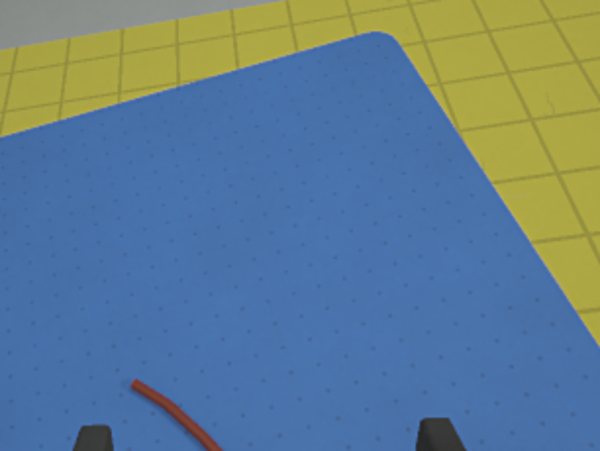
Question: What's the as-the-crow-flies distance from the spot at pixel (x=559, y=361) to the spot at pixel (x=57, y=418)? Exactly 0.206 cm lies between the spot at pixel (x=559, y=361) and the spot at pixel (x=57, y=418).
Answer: About 0.206 m, going by the photo. Is 0.206 cm a typo?

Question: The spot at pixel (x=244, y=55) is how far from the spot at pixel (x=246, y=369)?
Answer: It's about 0.204 m.

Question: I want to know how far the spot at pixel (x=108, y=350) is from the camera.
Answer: Depth: 0.278 m.

